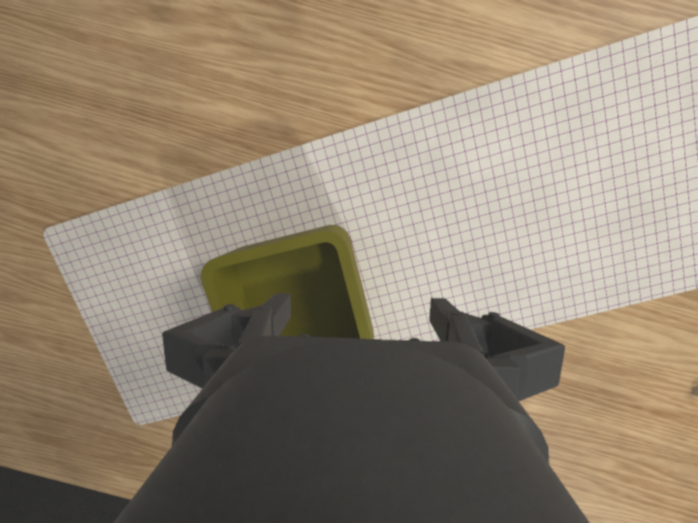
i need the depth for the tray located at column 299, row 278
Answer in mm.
271 millimeters
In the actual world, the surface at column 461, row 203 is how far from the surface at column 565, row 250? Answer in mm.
95 millimeters
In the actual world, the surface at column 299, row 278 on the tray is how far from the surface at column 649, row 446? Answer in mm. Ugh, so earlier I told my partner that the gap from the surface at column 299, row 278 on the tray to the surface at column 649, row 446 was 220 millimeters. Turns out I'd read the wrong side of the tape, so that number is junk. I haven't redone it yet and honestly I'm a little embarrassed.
363 millimeters
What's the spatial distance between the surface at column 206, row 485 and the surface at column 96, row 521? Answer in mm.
1814 millimeters
